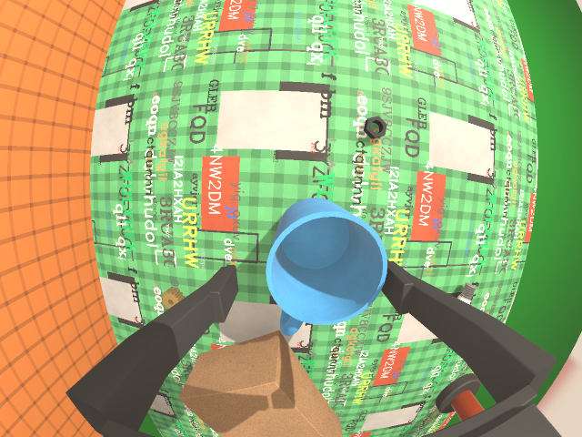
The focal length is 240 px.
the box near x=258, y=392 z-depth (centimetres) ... 17
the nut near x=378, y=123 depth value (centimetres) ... 21
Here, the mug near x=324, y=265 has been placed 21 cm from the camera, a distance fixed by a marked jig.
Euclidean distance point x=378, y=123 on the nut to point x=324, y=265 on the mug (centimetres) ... 14
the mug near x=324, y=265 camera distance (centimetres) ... 21
